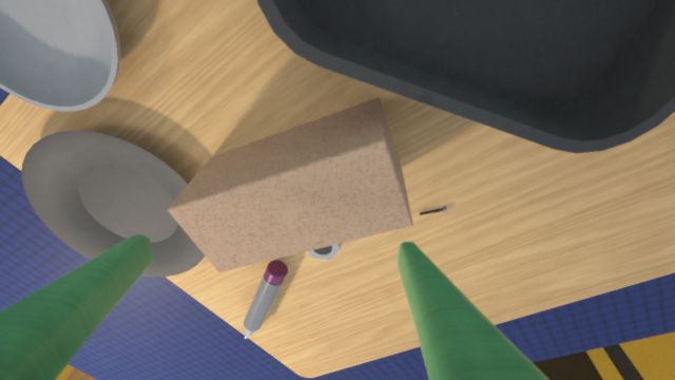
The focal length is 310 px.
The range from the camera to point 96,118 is 8.7 in.
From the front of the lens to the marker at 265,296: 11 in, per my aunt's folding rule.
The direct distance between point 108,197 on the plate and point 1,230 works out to 5.2 in.
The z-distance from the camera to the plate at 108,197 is 9.8 in.
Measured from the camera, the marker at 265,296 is 11 in away.
